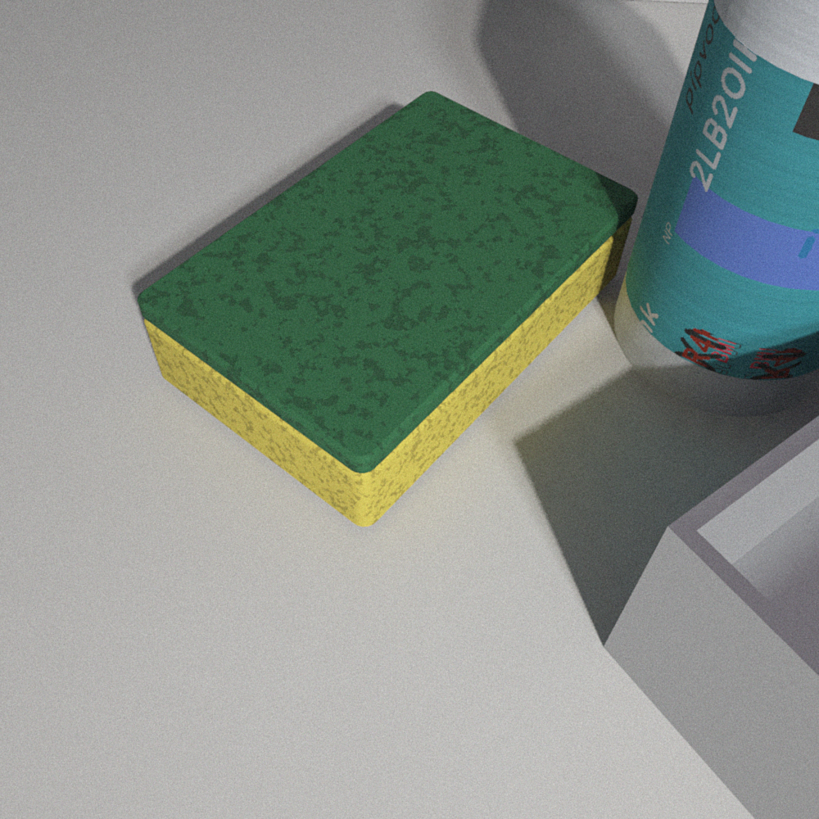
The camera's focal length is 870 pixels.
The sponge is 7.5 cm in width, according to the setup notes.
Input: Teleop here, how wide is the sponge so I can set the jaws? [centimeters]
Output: 7.5
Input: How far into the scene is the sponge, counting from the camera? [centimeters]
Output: 20.1
